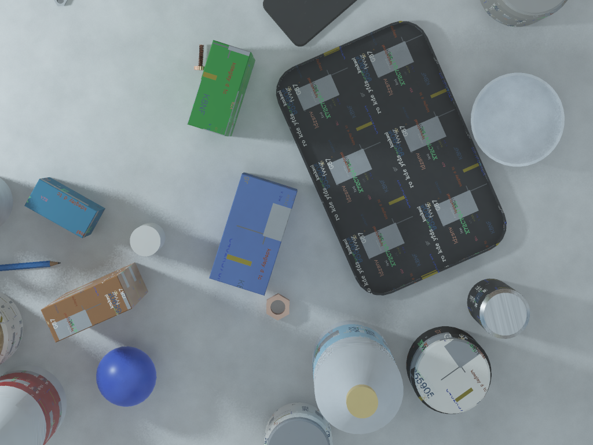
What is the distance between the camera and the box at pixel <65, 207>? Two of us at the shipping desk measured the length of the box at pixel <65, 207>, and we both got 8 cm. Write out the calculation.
Actual size = 8.0 cm (from the question)
Opposite edges: (33, 189), (96, 224)
Apparent size = √((96 - 33)² + (224 - 189)²) = 72 px
Focal length ≈ 1650 px
Distance from the camera = focal length × actual size / apparent size = 1650 × 8.0 / 72 = 183.3 cm
